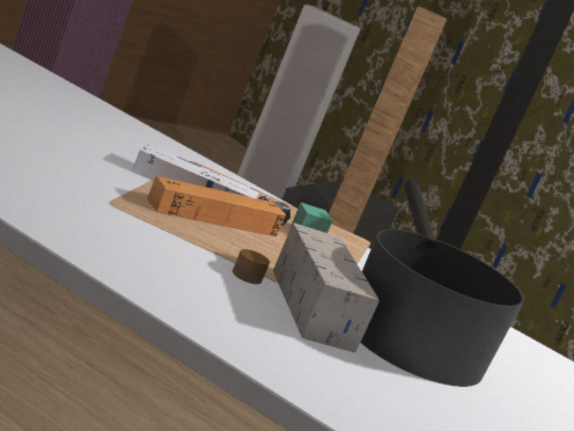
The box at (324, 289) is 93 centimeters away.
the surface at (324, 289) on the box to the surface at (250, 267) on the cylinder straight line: 11 centimeters.
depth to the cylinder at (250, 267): 102 centimeters.
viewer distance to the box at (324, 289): 93 centimeters.
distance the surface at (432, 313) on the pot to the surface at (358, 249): 32 centimeters.
